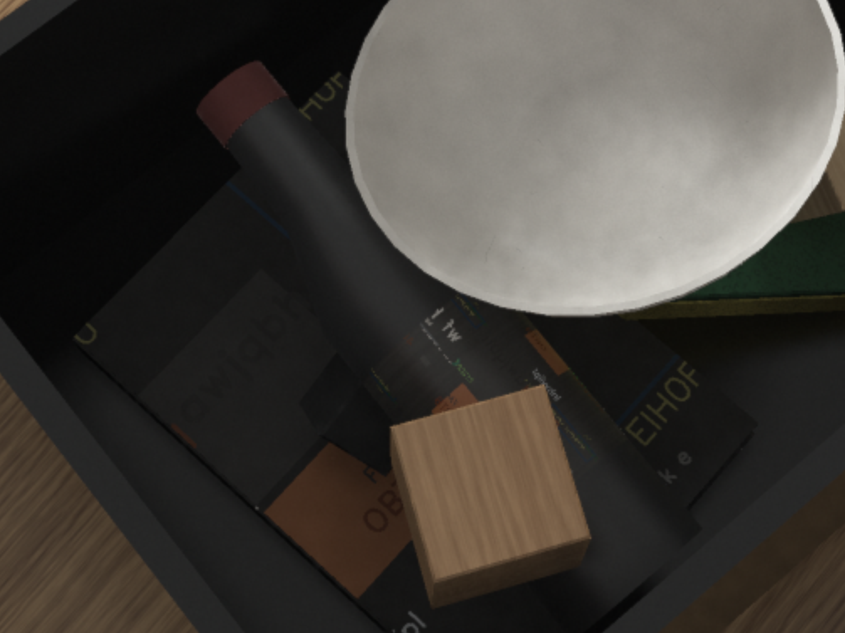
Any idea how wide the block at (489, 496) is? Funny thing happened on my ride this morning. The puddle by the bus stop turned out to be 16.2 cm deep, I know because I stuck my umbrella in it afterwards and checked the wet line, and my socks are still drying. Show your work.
Distance ≈ 72.6 cm
Edges: (407, 519), (571, 472)
Apparent size = √((571 - 407)² + (519 - 472)²) = 171 px
Focal length ≈ 2300 px
True size = distance × apparent size / focal length = 72.6 × 171 / 2300 = 5.4 cm
